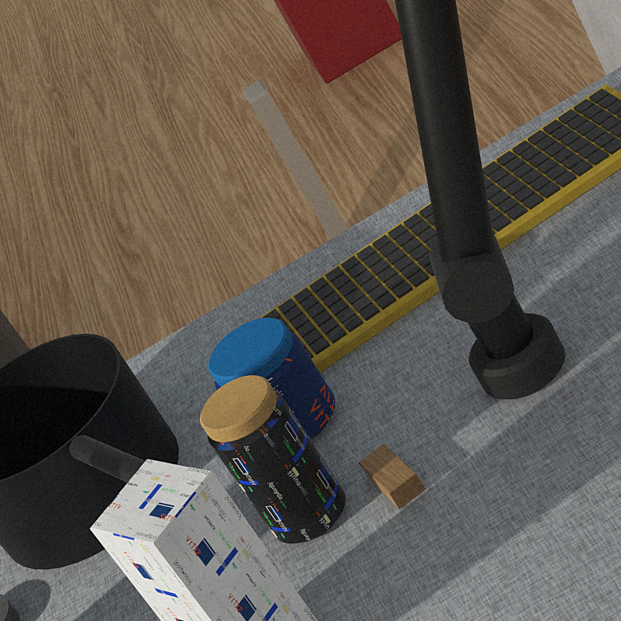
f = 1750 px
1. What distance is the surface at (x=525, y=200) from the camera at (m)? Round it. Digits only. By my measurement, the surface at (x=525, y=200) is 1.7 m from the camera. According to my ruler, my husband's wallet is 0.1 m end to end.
1.7
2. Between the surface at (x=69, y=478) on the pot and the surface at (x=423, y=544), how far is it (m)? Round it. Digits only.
0.3
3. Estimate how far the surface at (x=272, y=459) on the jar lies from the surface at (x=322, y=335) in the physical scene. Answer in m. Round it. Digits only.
0.3
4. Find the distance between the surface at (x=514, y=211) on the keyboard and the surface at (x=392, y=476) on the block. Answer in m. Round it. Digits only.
0.4
